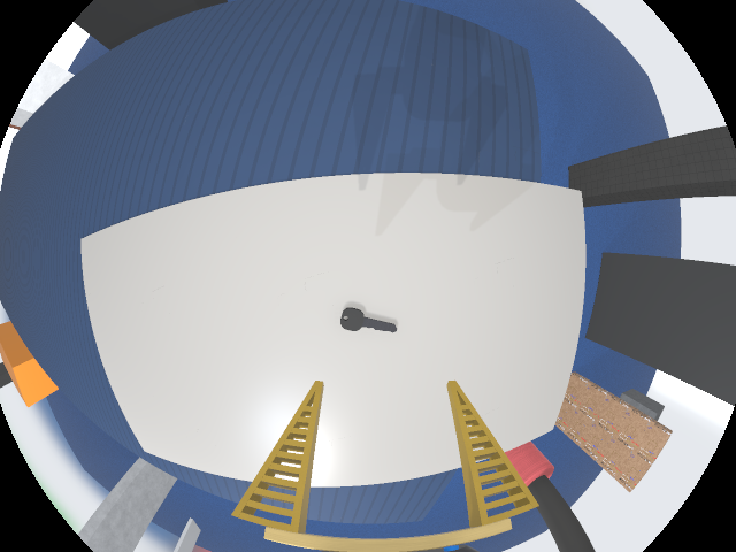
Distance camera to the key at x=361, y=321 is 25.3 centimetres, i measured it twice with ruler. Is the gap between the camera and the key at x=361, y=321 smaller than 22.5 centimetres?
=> no
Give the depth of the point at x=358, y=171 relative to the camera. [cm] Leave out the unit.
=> 24.1
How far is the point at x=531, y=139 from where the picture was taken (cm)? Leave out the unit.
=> 25
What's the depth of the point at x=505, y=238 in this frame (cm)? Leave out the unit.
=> 26
